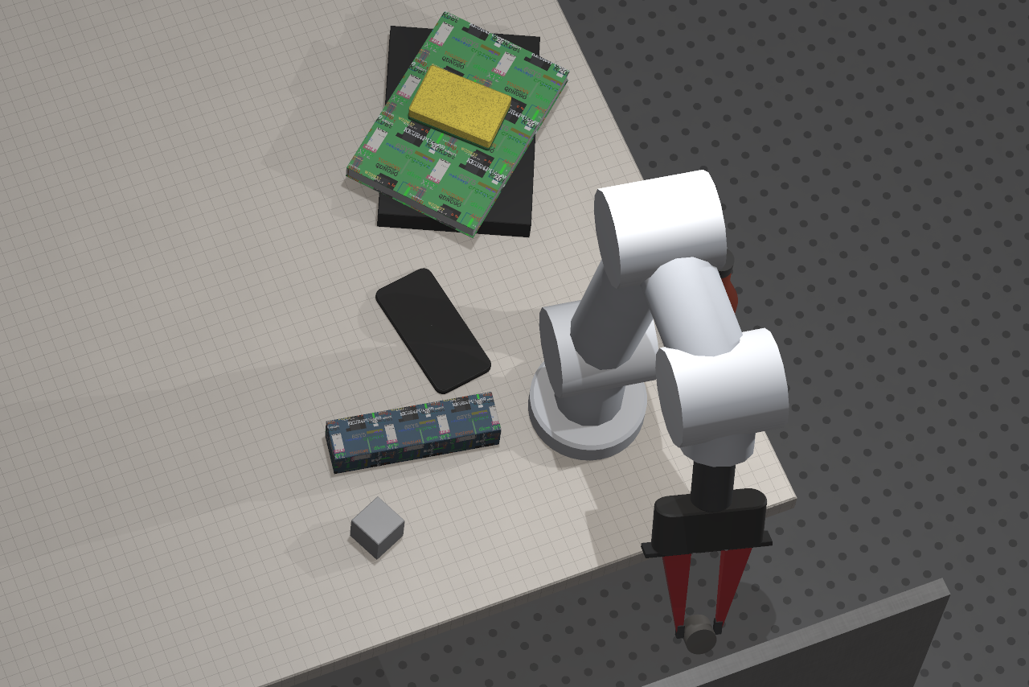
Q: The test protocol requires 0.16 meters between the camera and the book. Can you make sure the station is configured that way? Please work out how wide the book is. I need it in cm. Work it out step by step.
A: Distance from the camera ≈ 492.9 cm
Edges: (397, 87), (519, 160)
Size in the image = √((519 − 397)² + (160 − 87)²) = 142 px
Focal length ≈ 4270 px
Actual size = distance from the camera × size in the image / focal length = 492.9 × 142 / 4270 = 16.4 cm
